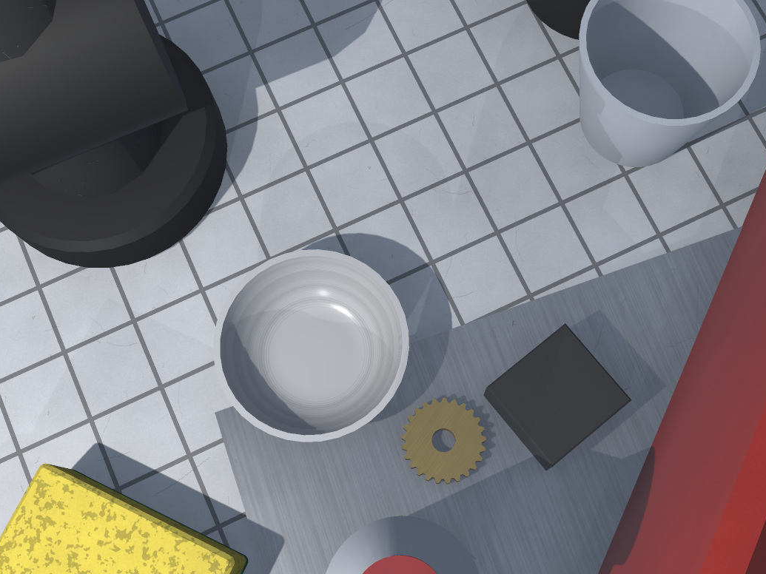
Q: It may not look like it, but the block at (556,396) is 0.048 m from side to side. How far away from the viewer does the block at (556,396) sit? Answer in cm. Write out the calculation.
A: True size ≈ 4.8 cm, as given
Opposite edges: (513, 431), (598, 362)
Size in the image = √((598 − 513)² + (431 − 362)²) = 109 px
Focal length ≈ 1020 px
Distance = focal length × true size ÷ size in the image = 1020 × 4.8 ÷ 109 = 44.9 cm
